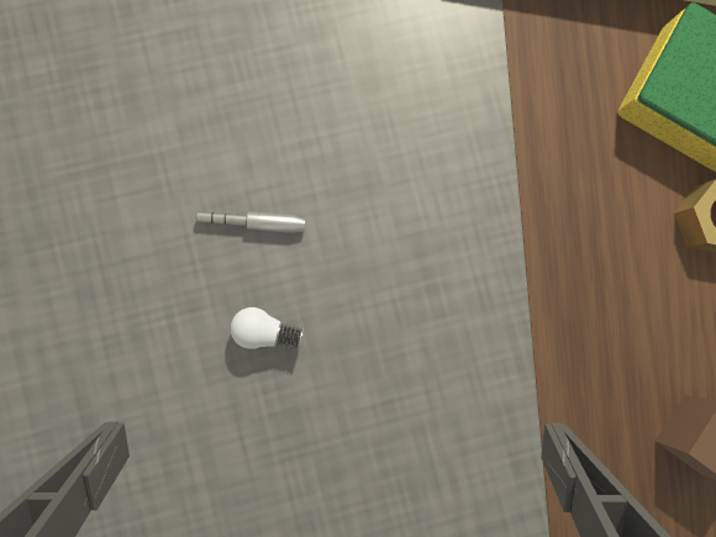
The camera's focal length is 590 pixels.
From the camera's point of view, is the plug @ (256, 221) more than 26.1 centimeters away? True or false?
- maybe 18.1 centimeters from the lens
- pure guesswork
true
